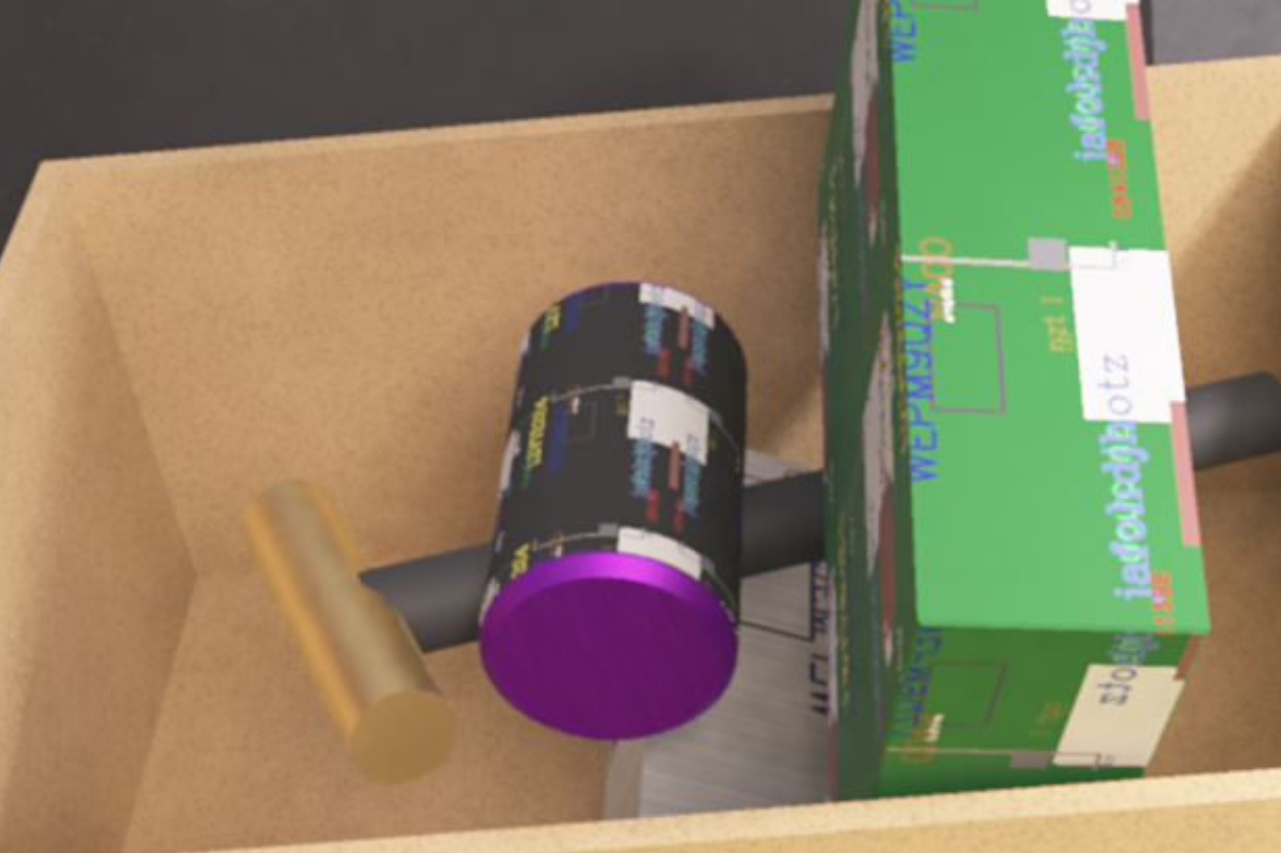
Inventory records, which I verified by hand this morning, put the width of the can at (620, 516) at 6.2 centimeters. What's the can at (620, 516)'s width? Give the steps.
Physical size ≈ 6.2 cm (your figure)
Answer: 6.2 cm
